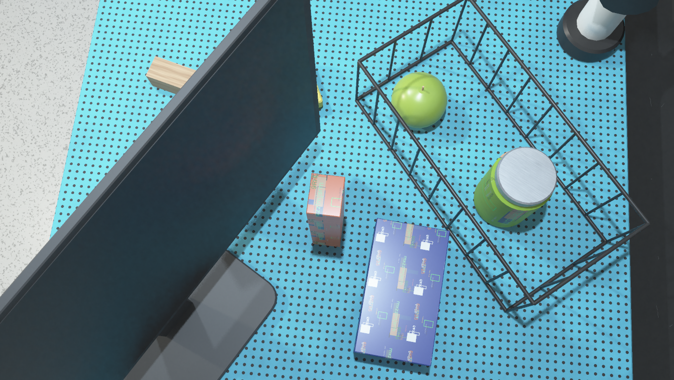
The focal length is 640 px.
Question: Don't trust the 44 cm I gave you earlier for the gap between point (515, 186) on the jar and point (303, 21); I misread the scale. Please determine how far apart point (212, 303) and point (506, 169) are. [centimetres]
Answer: 41.8

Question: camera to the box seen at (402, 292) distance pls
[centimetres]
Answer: 80.3

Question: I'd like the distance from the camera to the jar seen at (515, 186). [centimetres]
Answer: 77

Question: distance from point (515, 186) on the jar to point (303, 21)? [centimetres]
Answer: 36

